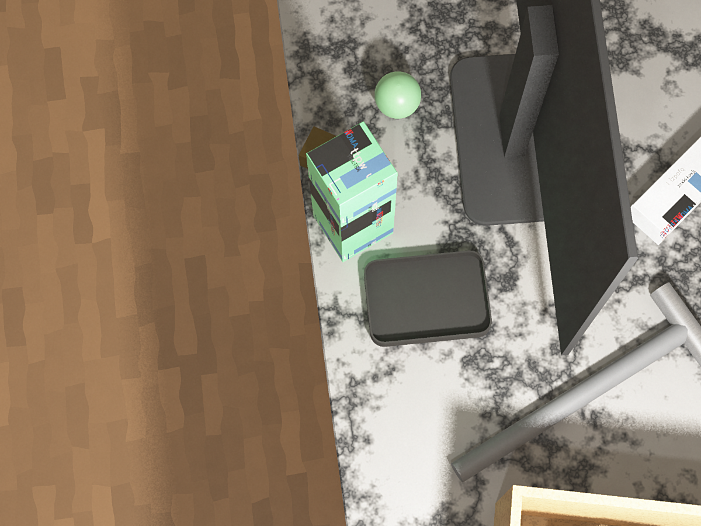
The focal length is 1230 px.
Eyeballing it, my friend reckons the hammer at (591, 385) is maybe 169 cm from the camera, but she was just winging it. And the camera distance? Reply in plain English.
The hammer at (591, 385) is at a depth of 139 cm.

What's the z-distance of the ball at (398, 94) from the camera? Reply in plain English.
The range from the camera to the ball at (398, 94) is 146 cm.

